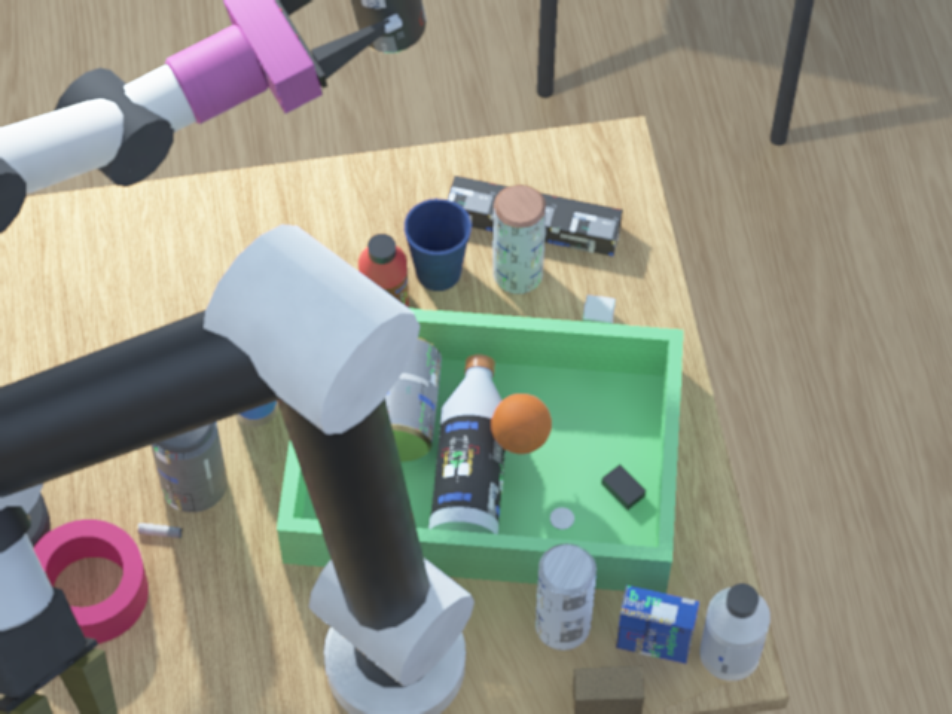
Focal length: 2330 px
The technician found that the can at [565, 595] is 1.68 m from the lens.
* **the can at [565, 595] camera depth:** 1.68 m
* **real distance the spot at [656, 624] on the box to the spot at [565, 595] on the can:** 0.08 m
